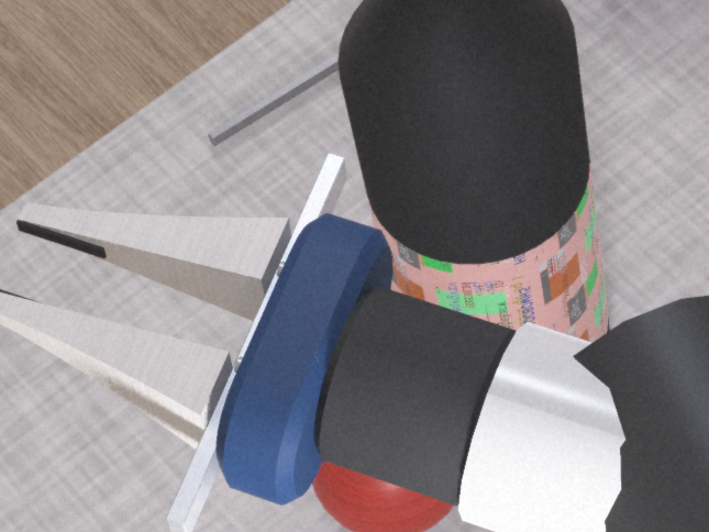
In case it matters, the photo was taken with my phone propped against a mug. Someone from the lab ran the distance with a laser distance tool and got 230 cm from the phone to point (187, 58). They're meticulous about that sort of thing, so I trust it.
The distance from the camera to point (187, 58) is 230 cm.
